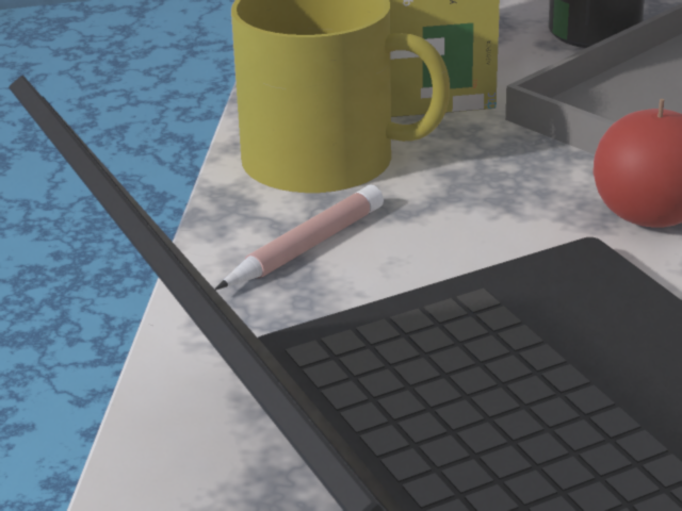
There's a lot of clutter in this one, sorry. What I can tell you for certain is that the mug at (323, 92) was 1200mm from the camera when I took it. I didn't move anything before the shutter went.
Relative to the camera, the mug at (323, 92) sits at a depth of 1200mm.
